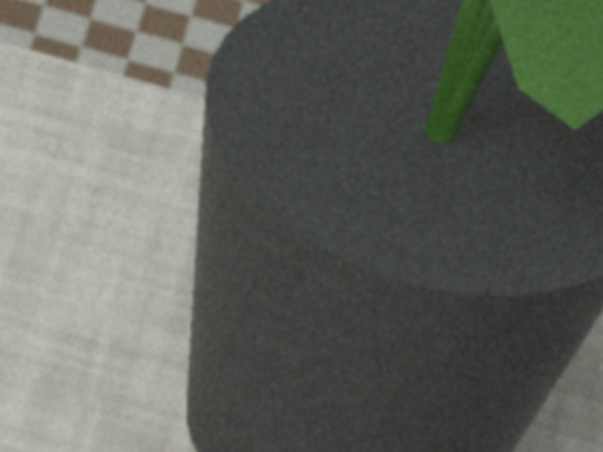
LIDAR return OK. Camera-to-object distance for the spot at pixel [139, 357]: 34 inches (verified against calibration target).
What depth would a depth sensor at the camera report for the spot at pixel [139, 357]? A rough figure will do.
34 inches.
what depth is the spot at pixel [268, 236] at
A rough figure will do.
31 inches.
